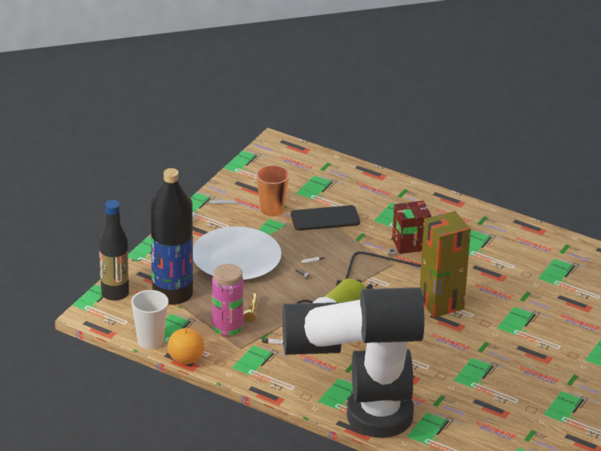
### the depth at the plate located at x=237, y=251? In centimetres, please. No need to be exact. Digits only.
487

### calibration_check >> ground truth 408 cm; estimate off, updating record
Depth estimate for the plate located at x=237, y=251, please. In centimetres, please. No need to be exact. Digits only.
408

